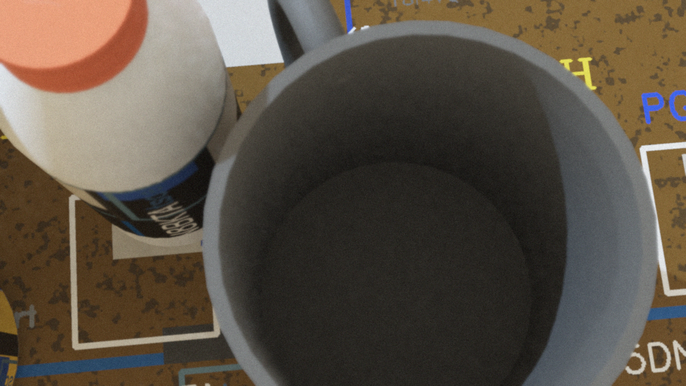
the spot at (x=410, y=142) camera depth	25 cm
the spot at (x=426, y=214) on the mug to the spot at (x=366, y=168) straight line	2 cm
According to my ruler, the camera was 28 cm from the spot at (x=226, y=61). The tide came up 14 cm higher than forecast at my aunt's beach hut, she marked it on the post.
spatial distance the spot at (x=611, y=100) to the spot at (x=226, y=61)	12 cm
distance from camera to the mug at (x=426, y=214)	27 cm
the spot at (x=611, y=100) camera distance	28 cm
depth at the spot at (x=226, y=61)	28 cm
